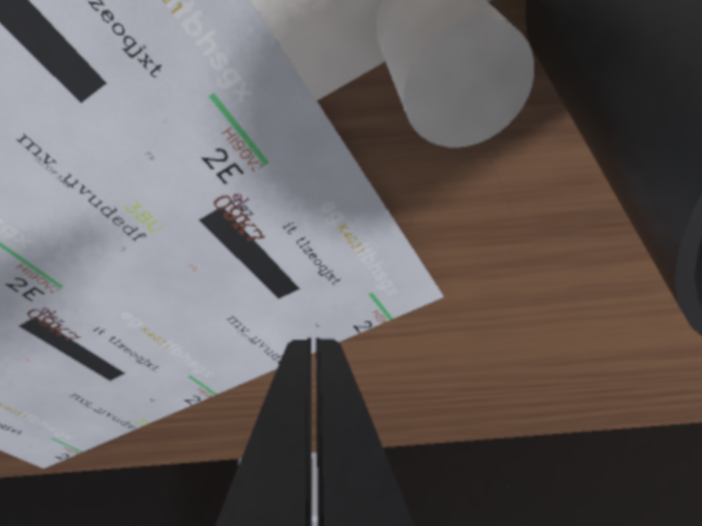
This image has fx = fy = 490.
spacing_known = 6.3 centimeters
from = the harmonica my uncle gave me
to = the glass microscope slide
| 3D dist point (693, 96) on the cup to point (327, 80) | 11 centimeters |
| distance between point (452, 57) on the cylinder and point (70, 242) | 17 centimeters |
